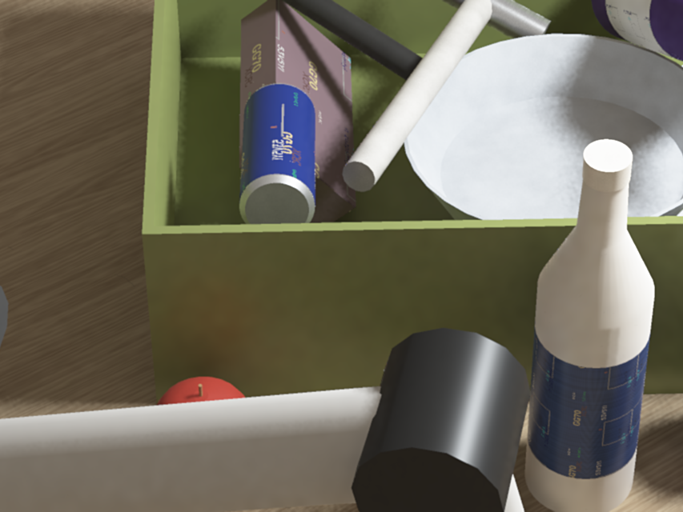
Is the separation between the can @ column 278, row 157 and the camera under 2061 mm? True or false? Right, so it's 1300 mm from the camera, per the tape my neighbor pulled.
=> true
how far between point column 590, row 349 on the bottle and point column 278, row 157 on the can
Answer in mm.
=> 212 mm
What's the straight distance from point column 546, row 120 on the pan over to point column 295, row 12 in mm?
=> 173 mm
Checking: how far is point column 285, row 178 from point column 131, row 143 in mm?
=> 234 mm
